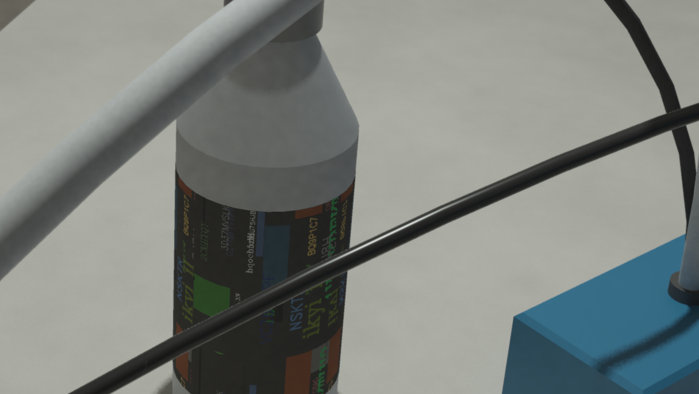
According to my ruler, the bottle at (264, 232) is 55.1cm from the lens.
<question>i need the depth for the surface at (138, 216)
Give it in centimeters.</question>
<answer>74.7cm.</answer>
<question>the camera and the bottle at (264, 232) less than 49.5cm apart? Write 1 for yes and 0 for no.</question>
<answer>0</answer>
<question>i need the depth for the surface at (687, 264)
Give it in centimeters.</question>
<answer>61cm.</answer>
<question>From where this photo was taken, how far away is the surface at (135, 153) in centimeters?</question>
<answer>25.8cm.</answer>
